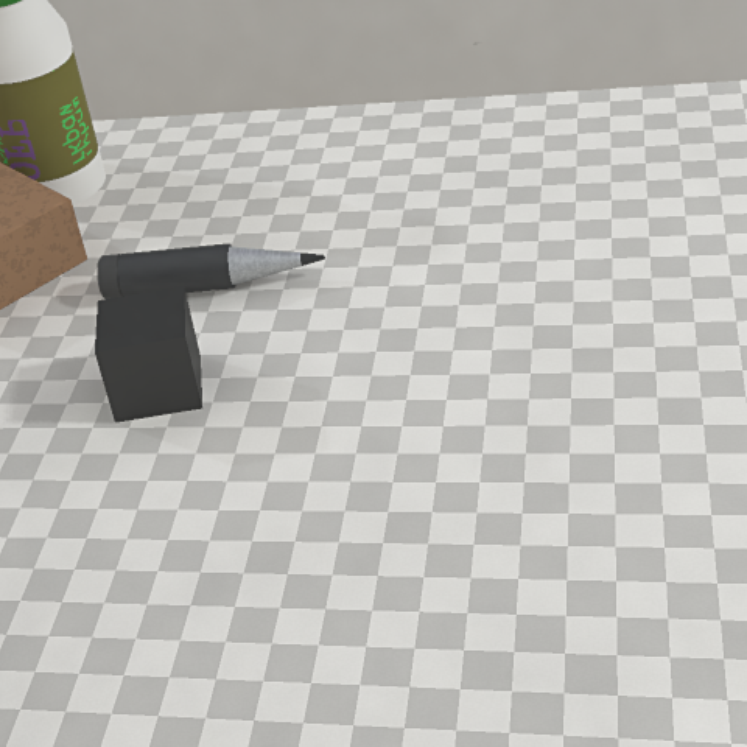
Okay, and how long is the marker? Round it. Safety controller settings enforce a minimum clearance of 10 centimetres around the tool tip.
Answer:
9 centimetres
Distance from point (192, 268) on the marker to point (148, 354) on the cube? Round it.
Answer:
7 centimetres
